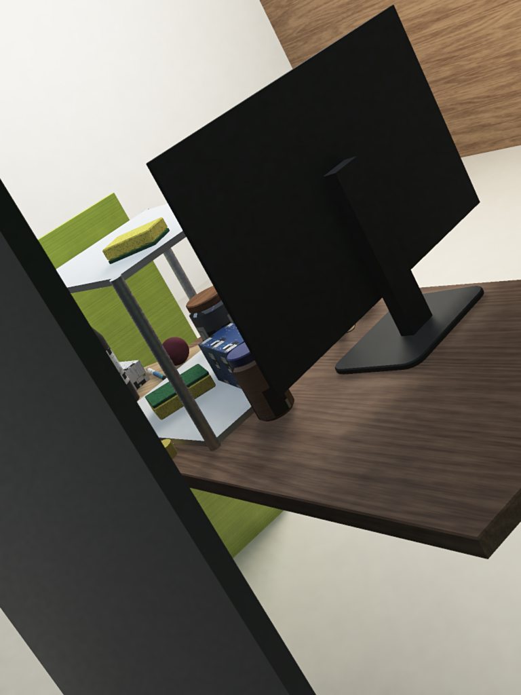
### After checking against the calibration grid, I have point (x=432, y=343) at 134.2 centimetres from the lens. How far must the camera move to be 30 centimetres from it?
104.2 centimetres

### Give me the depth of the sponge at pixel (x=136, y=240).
~139.9 centimetres

